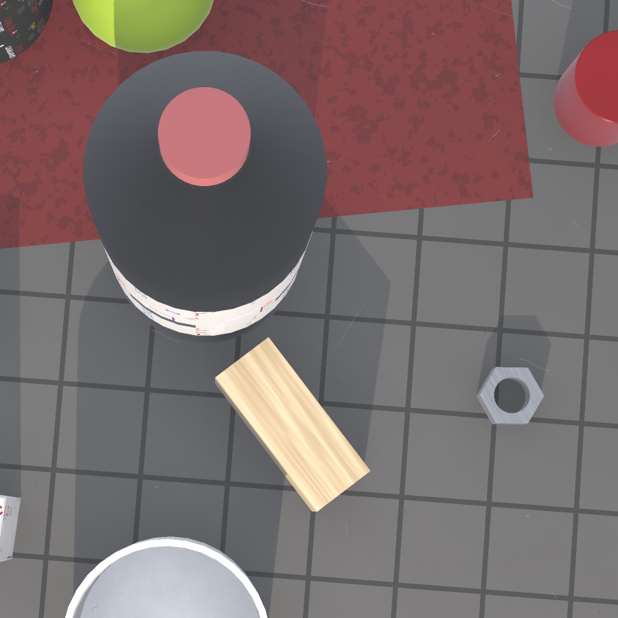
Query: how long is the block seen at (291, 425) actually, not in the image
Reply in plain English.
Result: 2.9 inches end to end.
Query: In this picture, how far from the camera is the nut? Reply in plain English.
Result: It's about 38.4 inches away.
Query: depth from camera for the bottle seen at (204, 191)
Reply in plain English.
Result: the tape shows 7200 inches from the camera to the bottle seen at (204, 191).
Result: I think there's been a mix-up: it looks like 27.9 inches, not 7200 inches.
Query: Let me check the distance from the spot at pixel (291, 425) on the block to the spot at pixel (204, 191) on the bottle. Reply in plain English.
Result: ~9.9 inches
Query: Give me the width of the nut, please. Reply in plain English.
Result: That'd be about 1.2 inches.
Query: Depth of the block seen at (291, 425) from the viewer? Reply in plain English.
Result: Somewhere near 37 inches.
